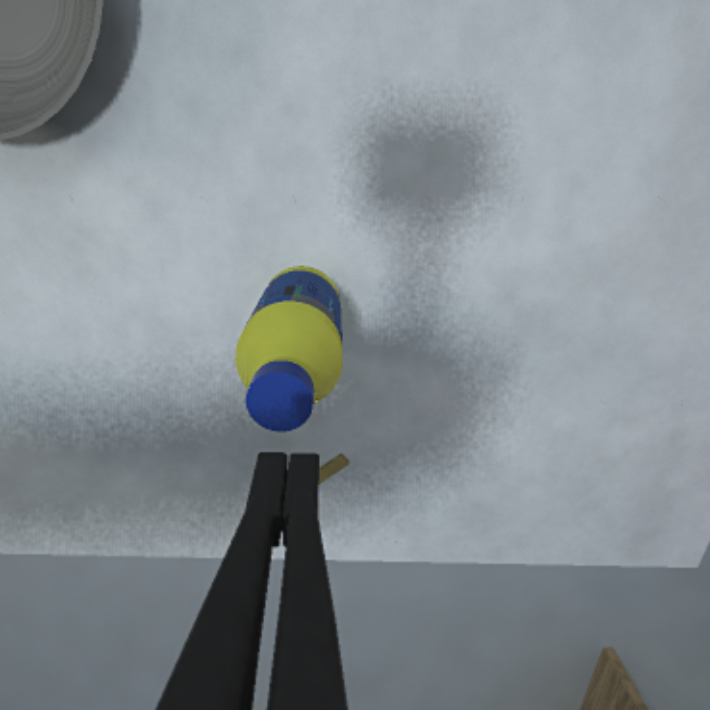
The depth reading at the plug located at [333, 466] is 39 cm.
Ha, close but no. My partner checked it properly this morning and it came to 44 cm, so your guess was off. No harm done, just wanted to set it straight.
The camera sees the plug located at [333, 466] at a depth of 44 cm.
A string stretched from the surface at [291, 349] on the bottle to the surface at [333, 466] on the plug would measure 22 cm.
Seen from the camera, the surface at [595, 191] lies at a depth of 36 cm.
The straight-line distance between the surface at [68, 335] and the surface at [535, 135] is 40 cm.
